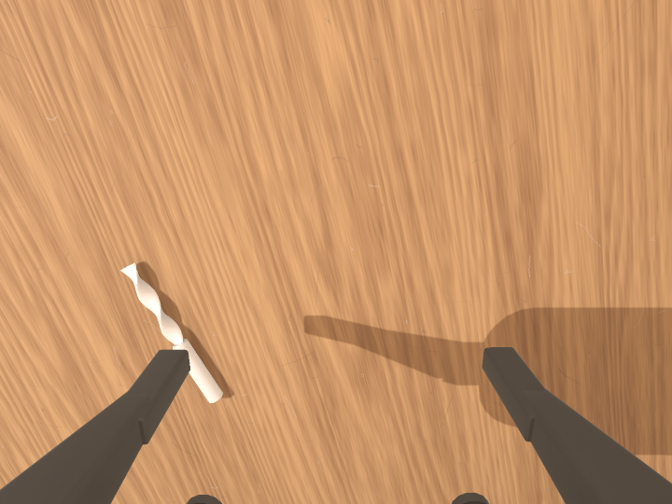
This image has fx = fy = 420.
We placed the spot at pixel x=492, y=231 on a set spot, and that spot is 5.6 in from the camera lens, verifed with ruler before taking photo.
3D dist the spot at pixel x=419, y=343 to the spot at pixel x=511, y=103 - 3.5 in
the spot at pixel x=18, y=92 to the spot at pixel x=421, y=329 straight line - 6.2 in
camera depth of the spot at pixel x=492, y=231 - 5.6 in
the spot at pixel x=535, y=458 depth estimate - 6.8 in
